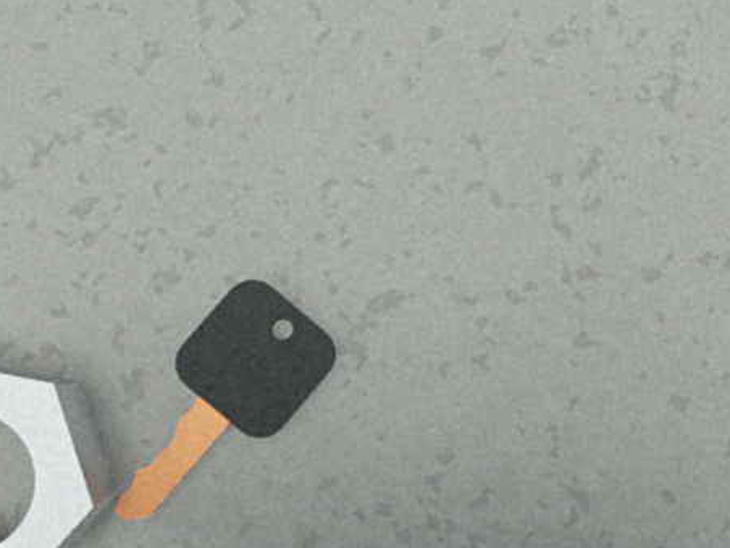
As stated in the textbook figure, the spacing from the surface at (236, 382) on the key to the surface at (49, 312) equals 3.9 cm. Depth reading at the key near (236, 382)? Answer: ~18.2 cm
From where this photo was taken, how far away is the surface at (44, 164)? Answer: ~18.8 cm
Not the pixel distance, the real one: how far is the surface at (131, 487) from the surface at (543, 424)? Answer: ~8.2 cm
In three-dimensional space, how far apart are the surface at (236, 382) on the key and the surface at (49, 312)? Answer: 3.9 cm
